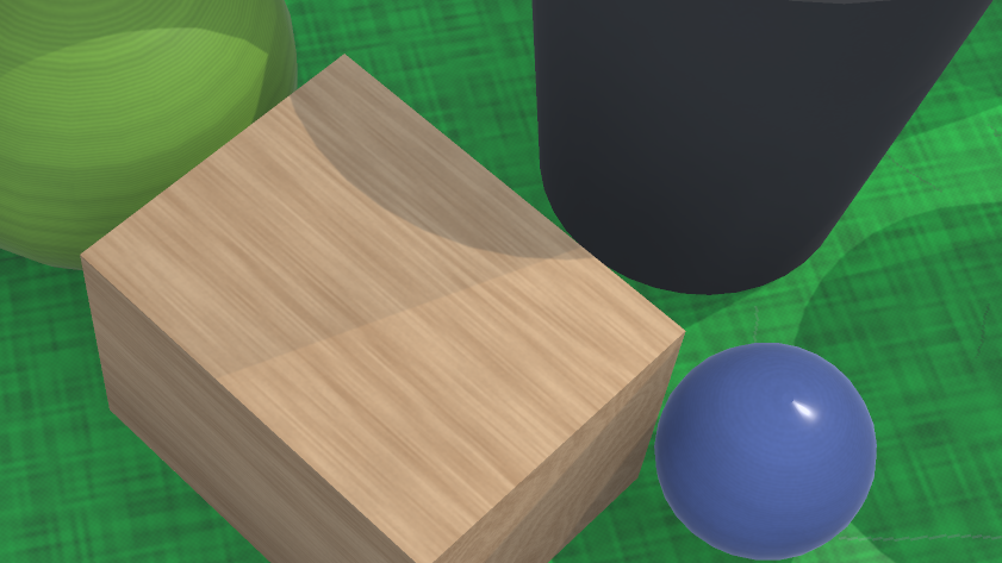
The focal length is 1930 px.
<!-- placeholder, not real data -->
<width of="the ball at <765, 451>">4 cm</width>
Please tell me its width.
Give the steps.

Depth: about 34.5 cm
Opposite edges: (688, 528), (843, 374)
Size in the image = sqrt((843 - 688)^2 + (528 - 374)^2) = 218 px
True size = depth * size in the image / focal length = 34.5 * 218 / 1930 = 3.9 cm
